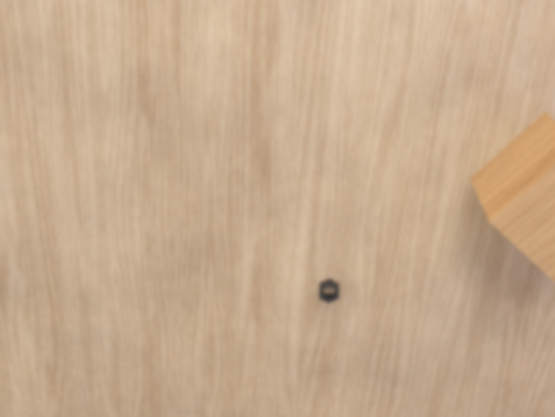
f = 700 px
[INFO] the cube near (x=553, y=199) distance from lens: 13.4 inches
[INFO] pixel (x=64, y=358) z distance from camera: 18.6 inches
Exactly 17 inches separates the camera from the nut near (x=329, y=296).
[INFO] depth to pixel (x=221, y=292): 17.3 inches
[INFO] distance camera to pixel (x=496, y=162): 15 inches
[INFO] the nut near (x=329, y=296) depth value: 17 inches
